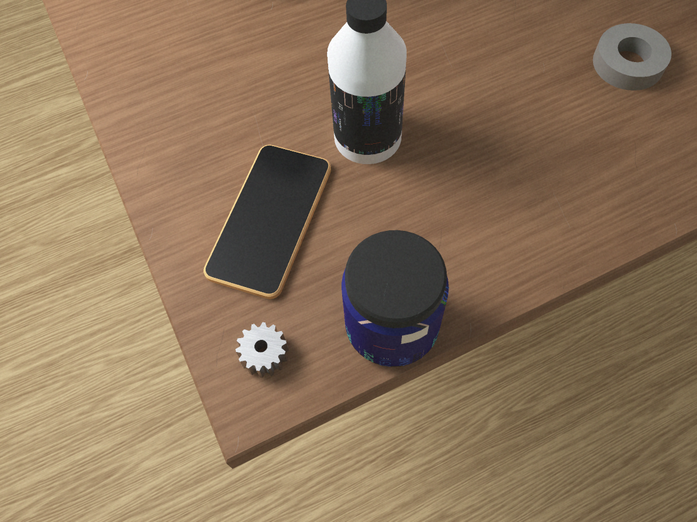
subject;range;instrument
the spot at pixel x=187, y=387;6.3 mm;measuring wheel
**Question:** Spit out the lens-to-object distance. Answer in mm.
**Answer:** Roughly 1272 mm. The 6.3 mm figure must have the wrong number or unit.

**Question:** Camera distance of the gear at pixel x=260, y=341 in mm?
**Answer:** approximately 535 mm

